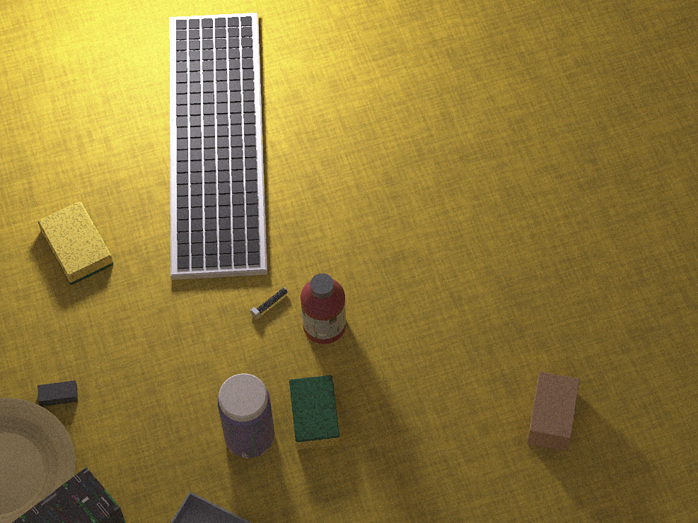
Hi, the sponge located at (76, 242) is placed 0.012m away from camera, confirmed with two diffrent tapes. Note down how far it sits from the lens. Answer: About 2.28m, going by the photo. Is 0.012m a typo?
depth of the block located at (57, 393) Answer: 2.19m
